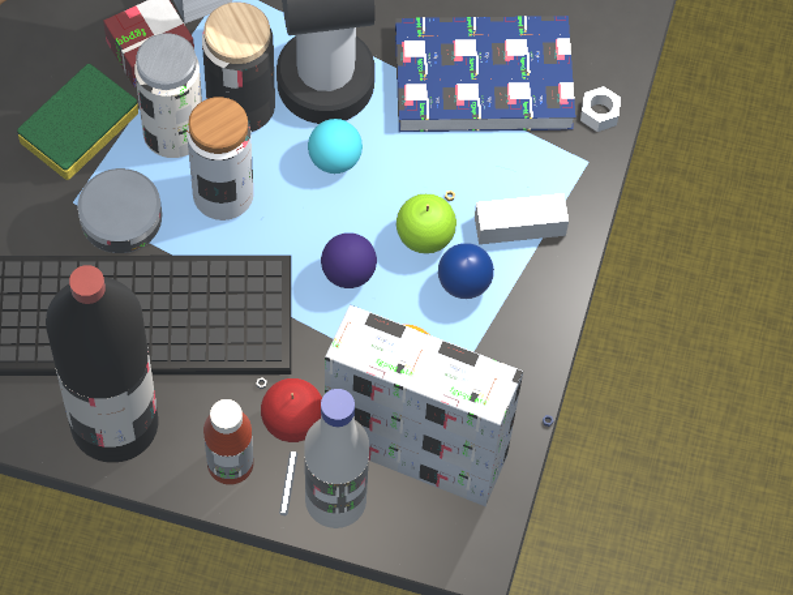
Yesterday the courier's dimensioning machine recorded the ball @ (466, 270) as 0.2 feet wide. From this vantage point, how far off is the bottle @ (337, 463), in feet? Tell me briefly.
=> The depth is 7.8 feet.
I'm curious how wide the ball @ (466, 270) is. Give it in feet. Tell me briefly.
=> It's 0.2 feet.
